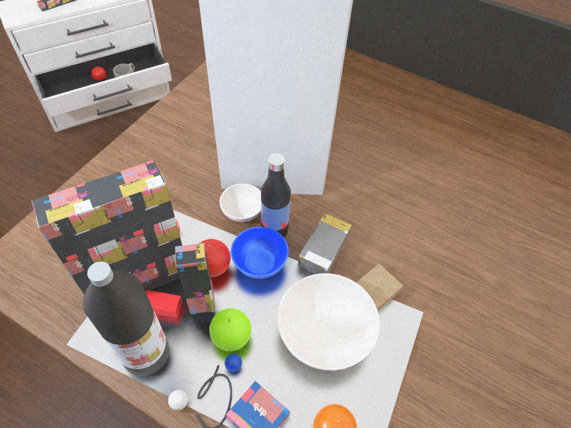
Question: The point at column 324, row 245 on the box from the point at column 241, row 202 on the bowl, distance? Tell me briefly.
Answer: Close to 9.1 inches.

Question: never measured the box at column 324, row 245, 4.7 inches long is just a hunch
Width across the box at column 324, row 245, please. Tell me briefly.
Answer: roughly 2.7 inches

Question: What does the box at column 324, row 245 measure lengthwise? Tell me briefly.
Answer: Around 5.1 inches long.

